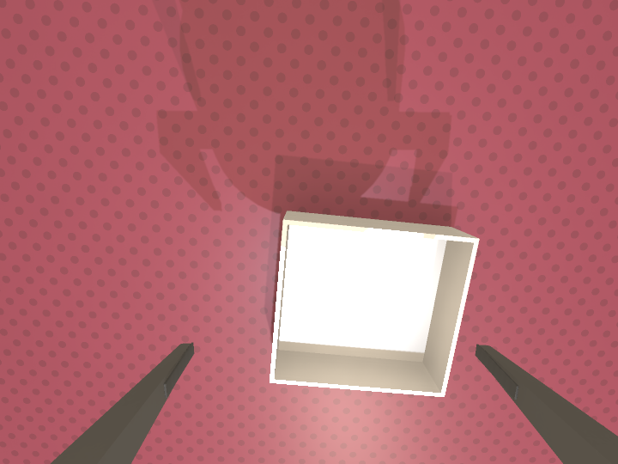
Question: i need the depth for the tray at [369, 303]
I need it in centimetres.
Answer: 21.1 cm.

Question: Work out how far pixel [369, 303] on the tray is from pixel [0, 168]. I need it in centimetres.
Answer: 25.2 cm.

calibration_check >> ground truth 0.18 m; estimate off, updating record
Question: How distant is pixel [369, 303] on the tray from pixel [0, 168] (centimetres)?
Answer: 18 cm.

